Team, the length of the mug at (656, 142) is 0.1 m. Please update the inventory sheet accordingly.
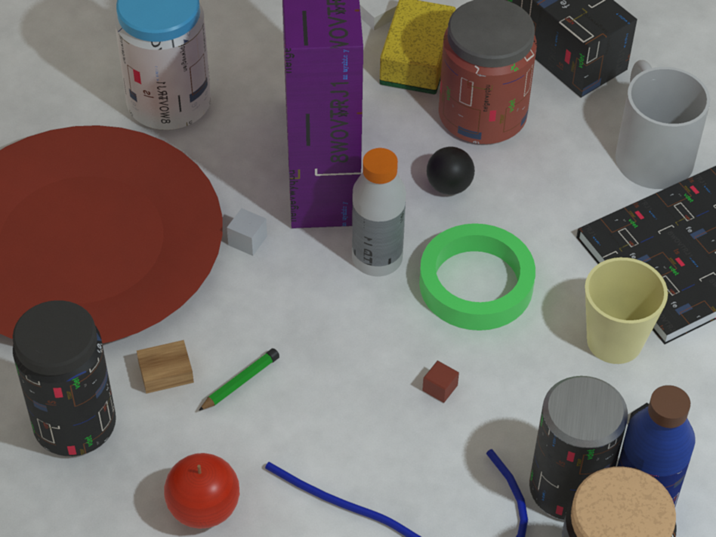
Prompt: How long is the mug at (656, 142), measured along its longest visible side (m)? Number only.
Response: 0.1

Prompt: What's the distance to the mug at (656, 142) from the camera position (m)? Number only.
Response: 1.3

